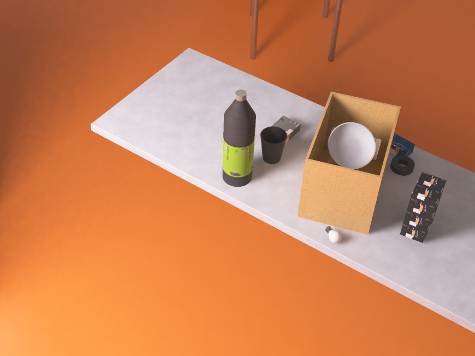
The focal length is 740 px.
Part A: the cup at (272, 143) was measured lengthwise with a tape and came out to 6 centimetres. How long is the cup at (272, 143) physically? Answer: 6 centimetres end to end.
